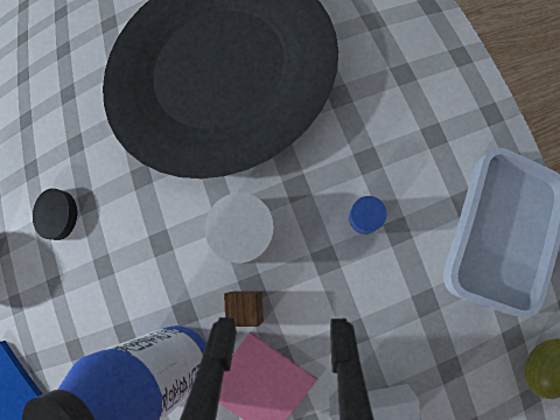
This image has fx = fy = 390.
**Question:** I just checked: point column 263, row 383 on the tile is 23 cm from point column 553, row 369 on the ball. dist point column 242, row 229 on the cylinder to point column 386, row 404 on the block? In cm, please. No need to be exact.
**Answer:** ~17 cm

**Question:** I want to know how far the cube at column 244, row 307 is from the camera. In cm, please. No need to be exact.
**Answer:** ~28 cm

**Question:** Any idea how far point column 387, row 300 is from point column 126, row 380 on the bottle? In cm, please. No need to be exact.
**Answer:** ~20 cm

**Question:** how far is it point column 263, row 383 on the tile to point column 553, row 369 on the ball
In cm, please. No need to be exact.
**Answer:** 23 cm

